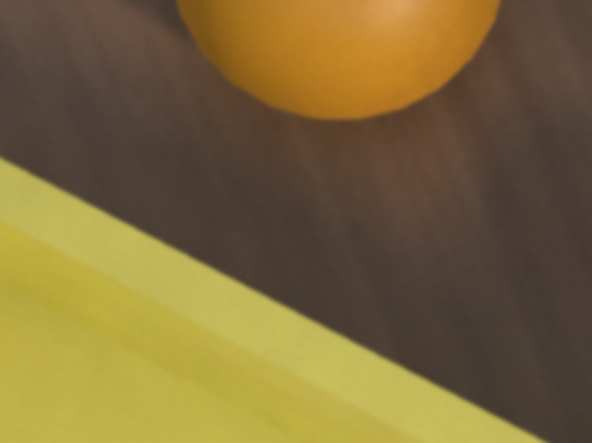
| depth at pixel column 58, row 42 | 69 centimetres. |
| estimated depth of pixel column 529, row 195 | 68 centimetres. |
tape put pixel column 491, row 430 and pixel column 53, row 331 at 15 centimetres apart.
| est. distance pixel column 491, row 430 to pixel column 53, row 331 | 15 centimetres. |
